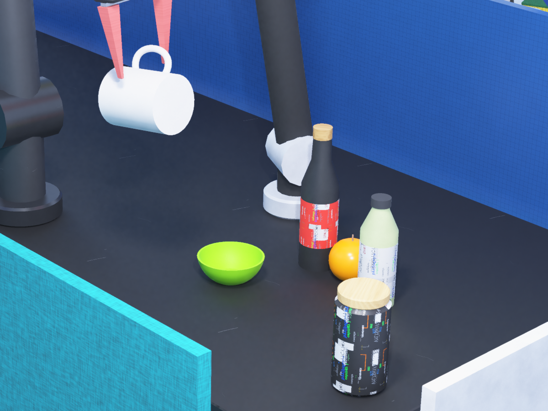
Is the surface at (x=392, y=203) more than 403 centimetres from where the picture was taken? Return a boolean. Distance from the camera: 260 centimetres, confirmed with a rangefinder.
False.
